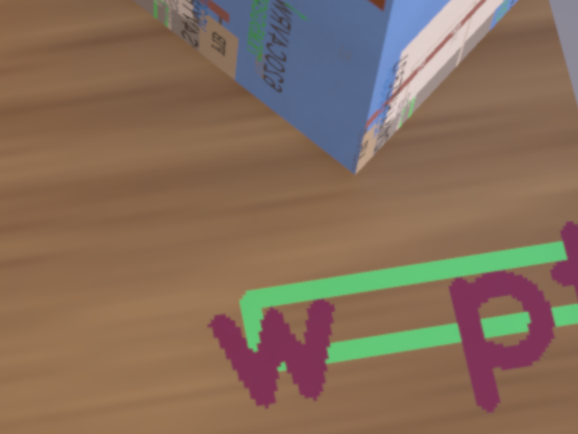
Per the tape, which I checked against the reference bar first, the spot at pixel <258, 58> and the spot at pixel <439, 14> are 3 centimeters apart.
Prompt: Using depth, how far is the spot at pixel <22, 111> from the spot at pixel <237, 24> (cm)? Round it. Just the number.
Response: 4

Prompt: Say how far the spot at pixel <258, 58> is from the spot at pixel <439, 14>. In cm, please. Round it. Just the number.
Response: 3

